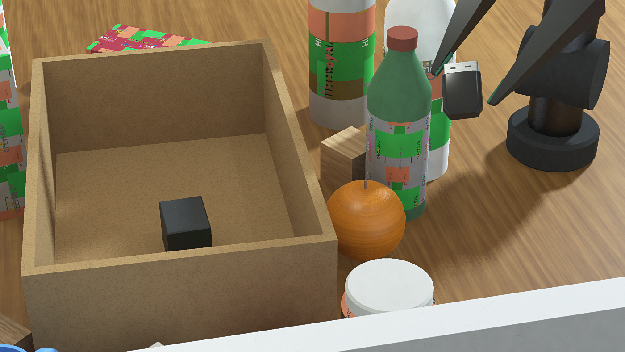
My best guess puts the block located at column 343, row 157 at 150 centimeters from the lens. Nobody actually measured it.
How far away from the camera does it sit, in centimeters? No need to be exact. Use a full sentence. Seen from the camera, the block located at column 343, row 157 lies at a depth of 118 centimeters.
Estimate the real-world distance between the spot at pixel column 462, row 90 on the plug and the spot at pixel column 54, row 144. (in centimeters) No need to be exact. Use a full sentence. The Euclidean distance from the spot at pixel column 462, row 90 on the plug to the spot at pixel column 54, row 144 measures 55 centimeters.
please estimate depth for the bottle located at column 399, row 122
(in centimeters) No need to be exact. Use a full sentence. The camera sees the bottle located at column 399, row 122 at a depth of 109 centimeters.
